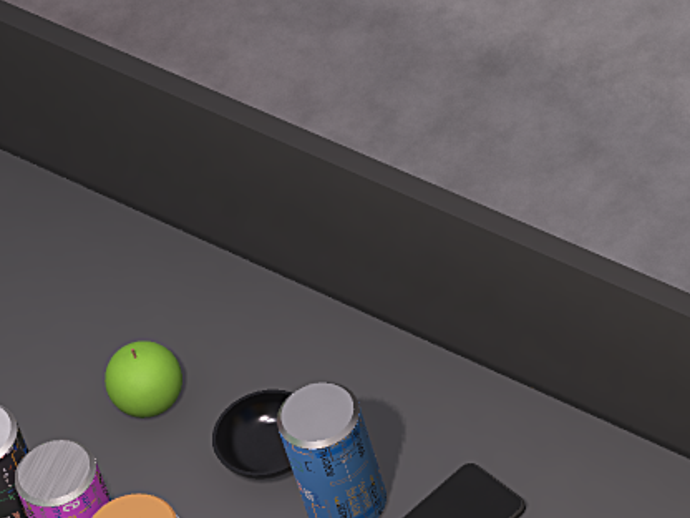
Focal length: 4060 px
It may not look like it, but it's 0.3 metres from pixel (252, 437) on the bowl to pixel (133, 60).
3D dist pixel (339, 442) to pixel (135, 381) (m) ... 0.2
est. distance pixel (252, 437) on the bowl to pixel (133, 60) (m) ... 0.3
